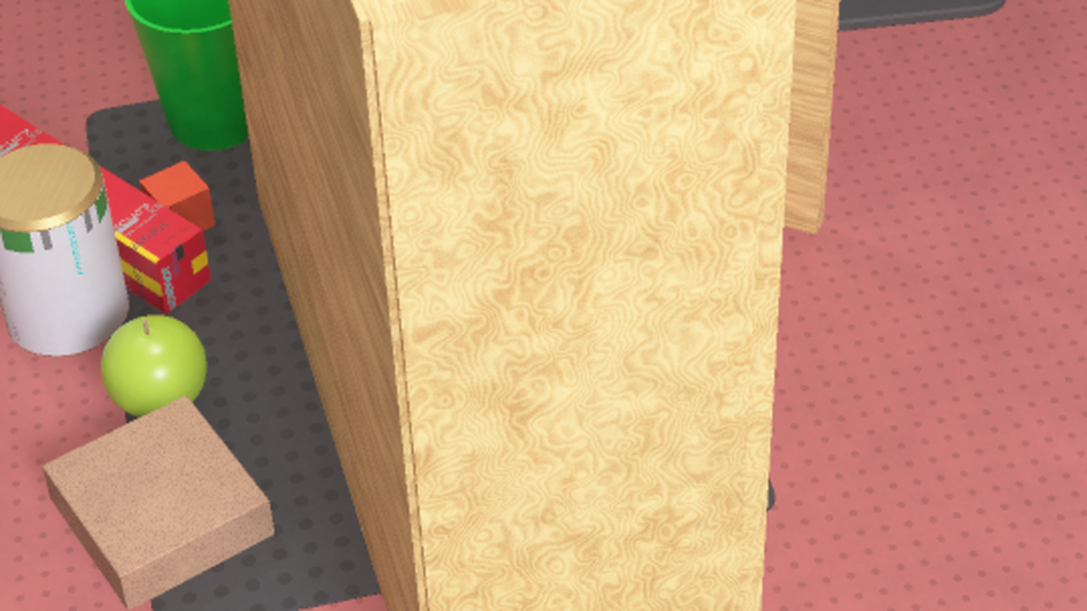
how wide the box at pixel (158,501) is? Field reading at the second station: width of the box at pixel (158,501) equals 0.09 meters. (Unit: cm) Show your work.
Actual span = 9.0 cm (from the question)
So the width is 9.0 cm.
